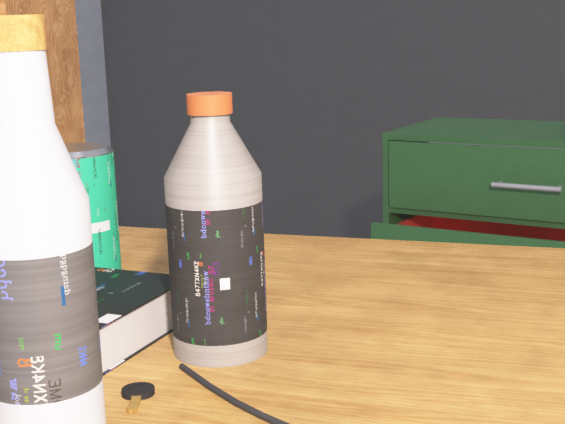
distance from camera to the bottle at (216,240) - 601 millimetres
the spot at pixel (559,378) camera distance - 584 millimetres
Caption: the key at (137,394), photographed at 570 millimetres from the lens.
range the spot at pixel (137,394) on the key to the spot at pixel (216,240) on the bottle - 108 millimetres
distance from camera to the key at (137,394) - 570 millimetres
